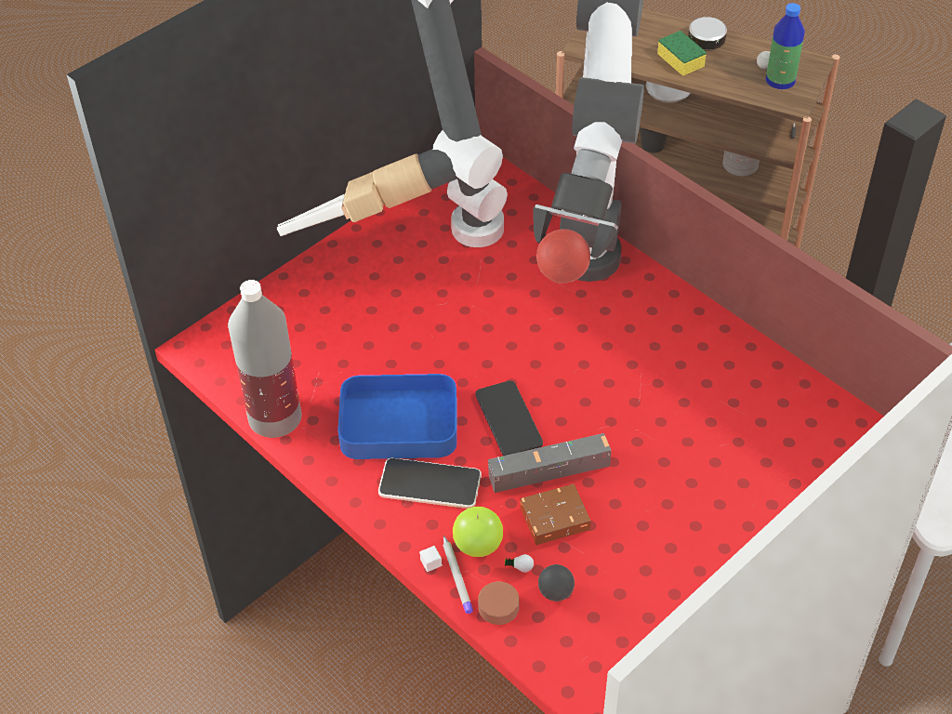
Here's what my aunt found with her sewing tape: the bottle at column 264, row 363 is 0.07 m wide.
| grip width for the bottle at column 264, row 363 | 0.07 m |
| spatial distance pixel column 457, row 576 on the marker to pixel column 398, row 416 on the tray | 0.27 m |
